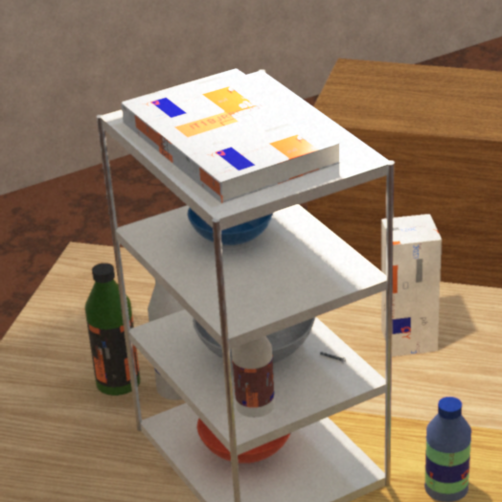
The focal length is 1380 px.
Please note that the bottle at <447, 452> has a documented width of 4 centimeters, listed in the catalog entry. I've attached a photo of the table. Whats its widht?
The physical width of the bottle at <447, 452> comes out to 4 centimeters.
